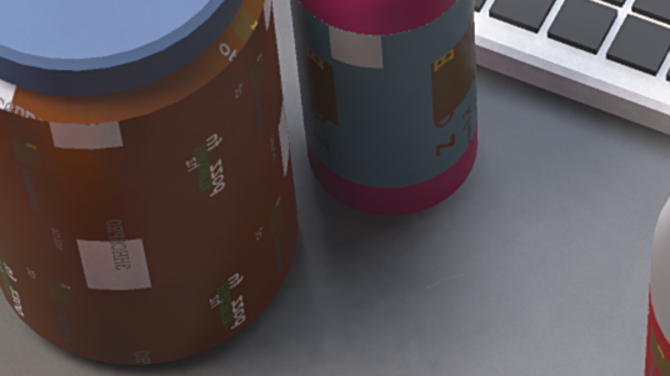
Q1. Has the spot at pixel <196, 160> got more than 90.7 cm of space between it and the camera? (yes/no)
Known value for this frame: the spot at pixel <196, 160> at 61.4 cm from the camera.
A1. no

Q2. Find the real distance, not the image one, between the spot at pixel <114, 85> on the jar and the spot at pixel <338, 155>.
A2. 10.2 cm

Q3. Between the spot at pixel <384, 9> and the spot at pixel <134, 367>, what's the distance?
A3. 10.5 cm

